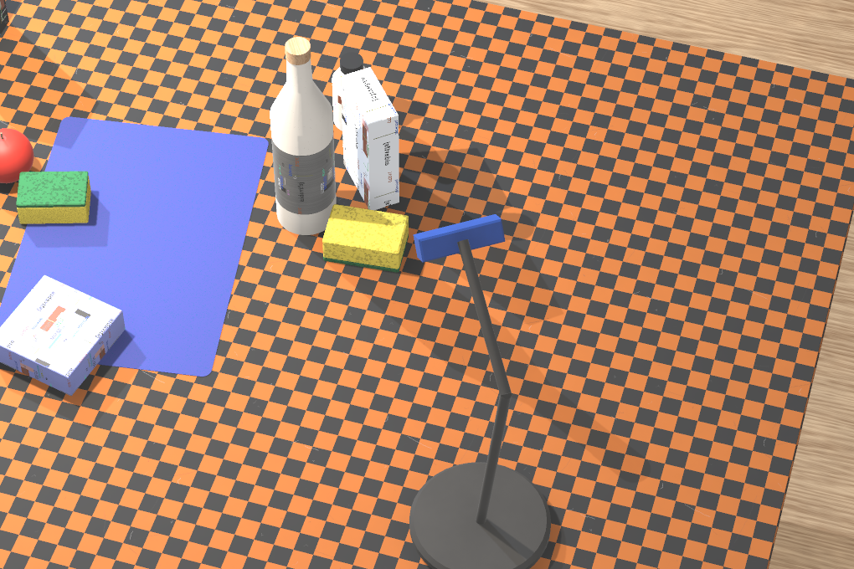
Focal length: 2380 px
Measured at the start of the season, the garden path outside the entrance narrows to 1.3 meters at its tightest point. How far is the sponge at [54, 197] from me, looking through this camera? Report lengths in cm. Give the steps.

Physical size ~ 9.2 cm
Opposite edges: (17, 198), (89, 196)
Size in the image = sqrt((89 - 17)**2 + (198 - 196)**2) = 72 px
Distance from the camera = focal length * physical size / size in the image = 2380 * 9.2 / 72 = 304.1 cm
